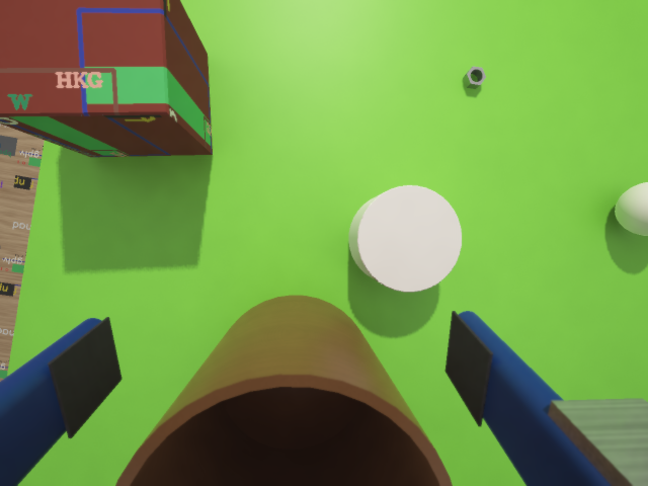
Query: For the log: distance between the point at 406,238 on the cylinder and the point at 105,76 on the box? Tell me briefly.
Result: approx 134 millimetres
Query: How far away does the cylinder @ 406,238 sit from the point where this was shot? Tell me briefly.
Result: Roughly 150 millimetres.
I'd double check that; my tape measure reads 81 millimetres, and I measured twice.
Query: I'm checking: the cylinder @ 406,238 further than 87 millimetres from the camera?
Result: no
